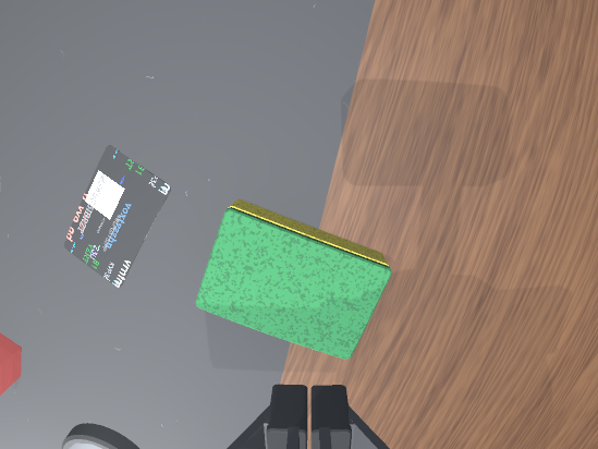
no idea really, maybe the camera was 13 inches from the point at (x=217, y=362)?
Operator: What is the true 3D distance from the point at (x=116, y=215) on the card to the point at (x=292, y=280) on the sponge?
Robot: 5 inches
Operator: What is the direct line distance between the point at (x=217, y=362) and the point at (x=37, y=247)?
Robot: 6.4 inches
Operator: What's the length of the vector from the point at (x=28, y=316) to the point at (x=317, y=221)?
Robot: 9.9 inches
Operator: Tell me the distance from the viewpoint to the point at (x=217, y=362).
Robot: 10.7 inches
